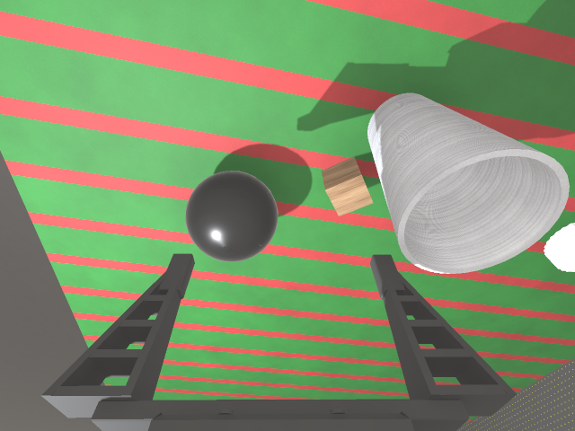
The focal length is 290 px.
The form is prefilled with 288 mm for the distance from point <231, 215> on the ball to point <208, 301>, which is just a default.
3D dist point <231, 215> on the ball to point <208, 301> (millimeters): 202
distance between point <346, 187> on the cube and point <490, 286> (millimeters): 254
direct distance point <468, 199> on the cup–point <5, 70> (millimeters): 315
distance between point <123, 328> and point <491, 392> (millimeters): 134
